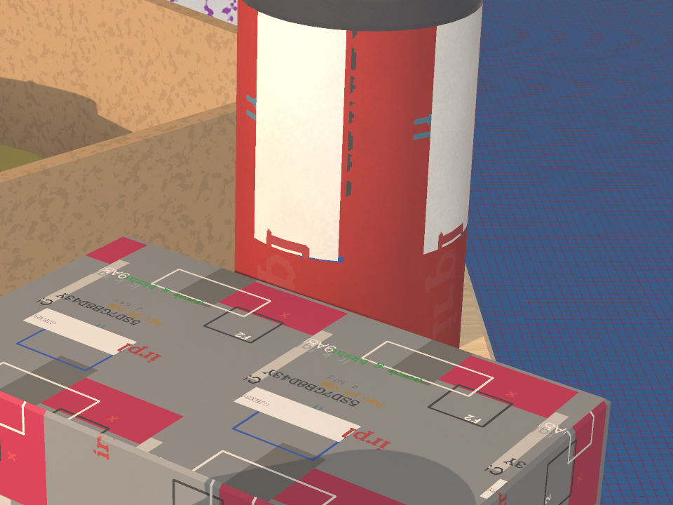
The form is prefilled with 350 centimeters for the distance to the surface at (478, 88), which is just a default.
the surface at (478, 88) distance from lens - 299 centimeters.
